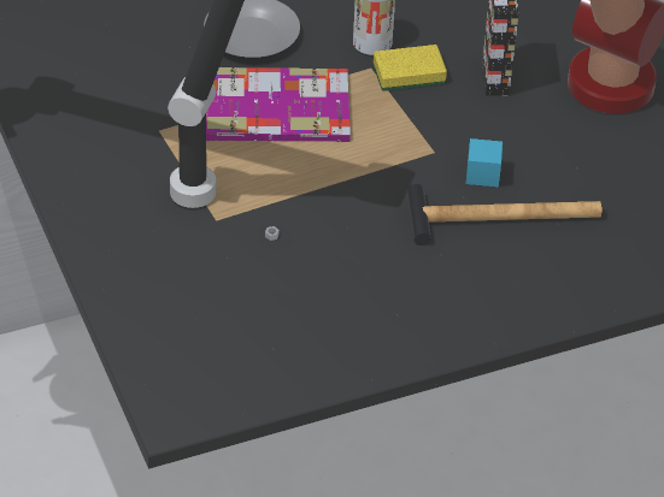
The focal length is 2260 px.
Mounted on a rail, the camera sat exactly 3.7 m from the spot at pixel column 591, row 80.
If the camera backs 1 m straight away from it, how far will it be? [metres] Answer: 4.7 m
